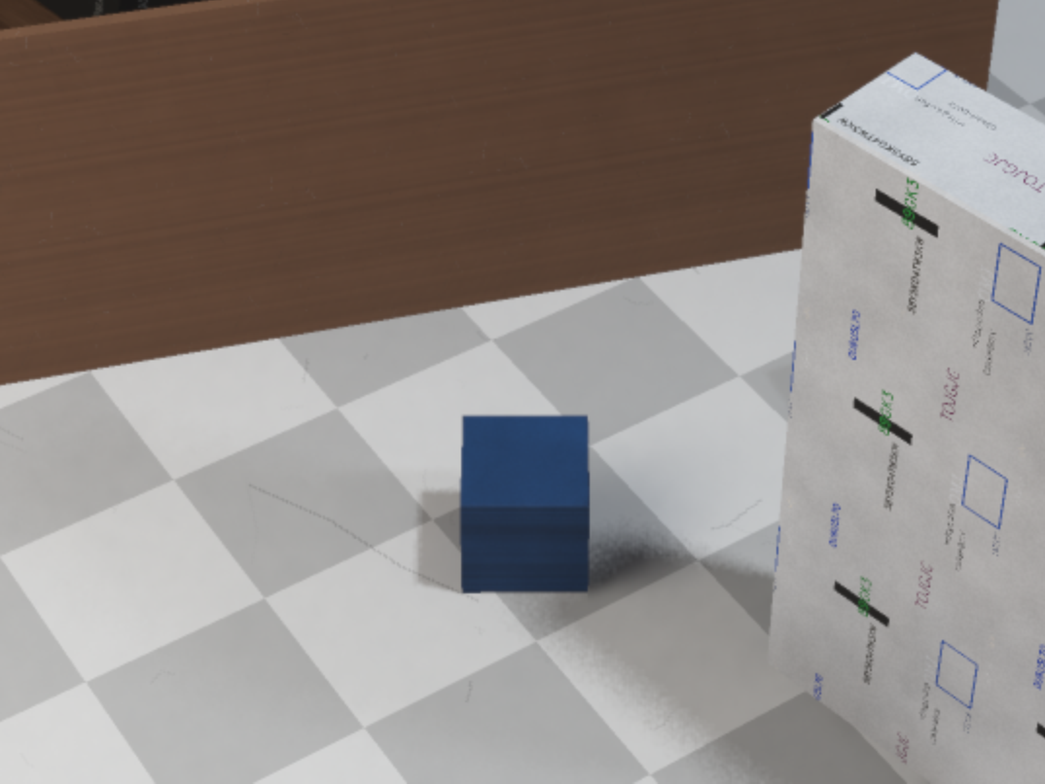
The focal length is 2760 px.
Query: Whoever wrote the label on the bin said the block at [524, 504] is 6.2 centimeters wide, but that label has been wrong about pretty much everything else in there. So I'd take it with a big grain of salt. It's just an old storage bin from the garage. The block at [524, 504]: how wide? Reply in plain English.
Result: Looks like 3.3 centimeters.
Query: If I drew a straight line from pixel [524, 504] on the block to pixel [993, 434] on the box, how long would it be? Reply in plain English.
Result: Looks like 15.2 centimeters.
